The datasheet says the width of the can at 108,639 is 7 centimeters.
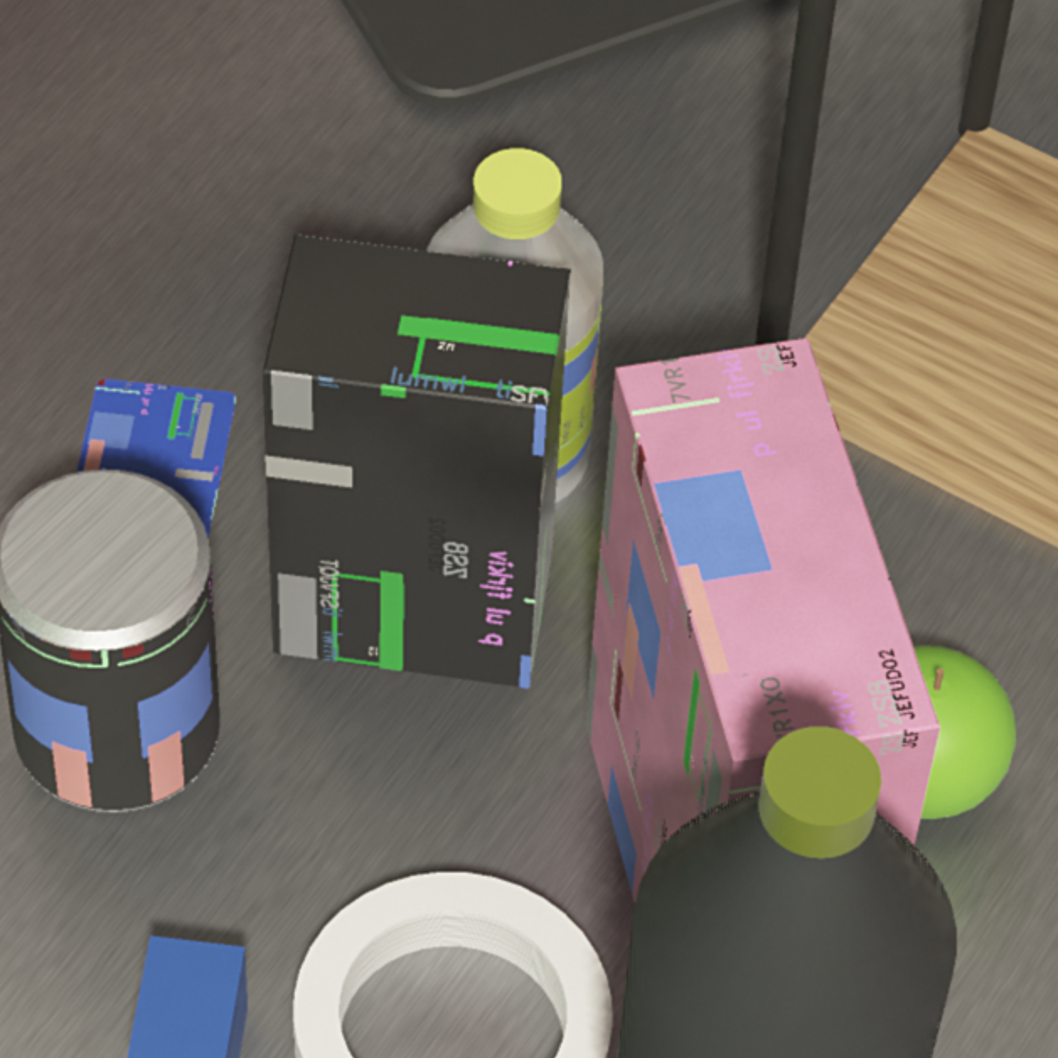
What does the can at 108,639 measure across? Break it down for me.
True size = 7.0 cm (from the question)
Answer: 7.0 cm
